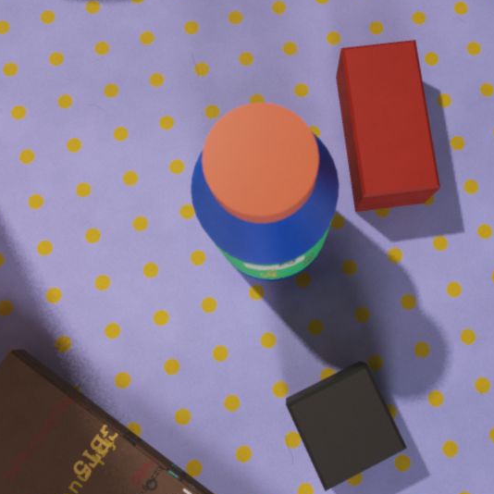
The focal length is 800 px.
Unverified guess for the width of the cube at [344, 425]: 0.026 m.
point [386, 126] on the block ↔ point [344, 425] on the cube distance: 0.111 m
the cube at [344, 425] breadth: 0.032 m
